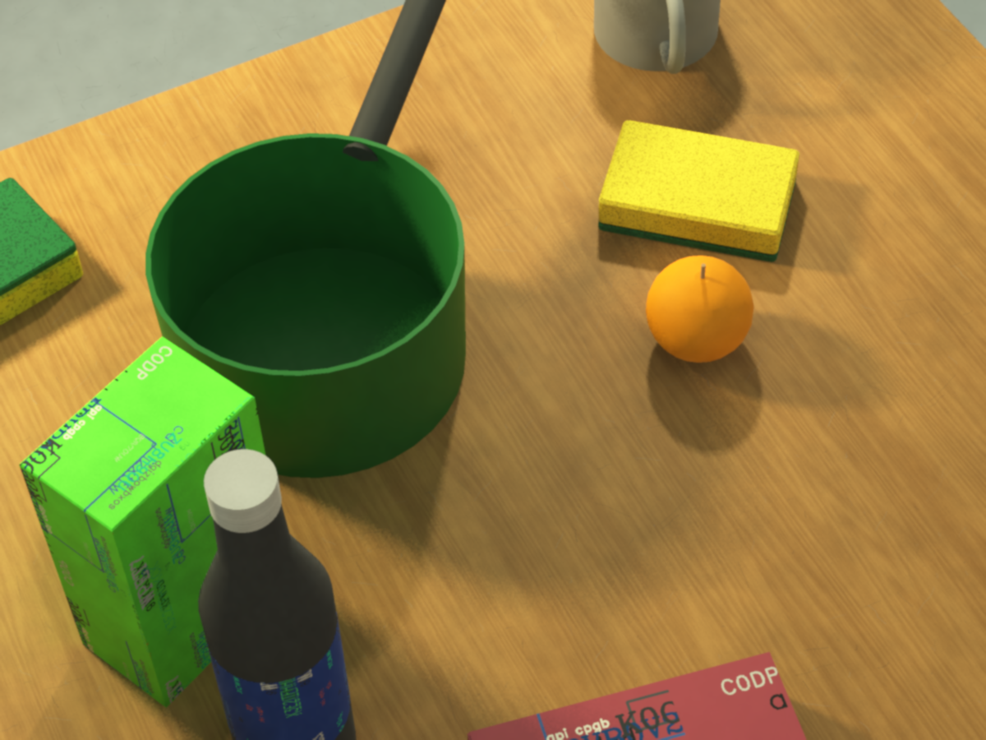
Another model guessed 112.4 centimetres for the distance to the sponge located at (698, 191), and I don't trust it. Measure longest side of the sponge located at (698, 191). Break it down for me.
Distance: about 121.9 cm
Edge pixels: (607, 173), (789, 207)
Apparent span = sqrt((789 - 607)^2 + (207 - 173)^2) = 185 px
Focal length: about 2080 px
True span = distance * apparent span / focal length = 121.9 * 185 / 2080 = 10.8 cm
